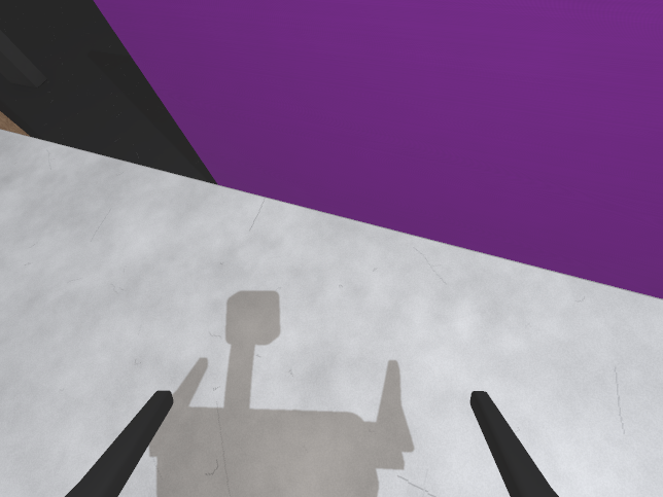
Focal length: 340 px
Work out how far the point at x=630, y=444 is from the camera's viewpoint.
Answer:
6.7 inches
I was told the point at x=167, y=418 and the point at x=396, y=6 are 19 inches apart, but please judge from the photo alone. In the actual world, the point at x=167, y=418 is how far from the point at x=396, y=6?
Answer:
18.4 inches
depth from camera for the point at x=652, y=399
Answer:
7 inches
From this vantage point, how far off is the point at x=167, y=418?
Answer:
8.3 inches
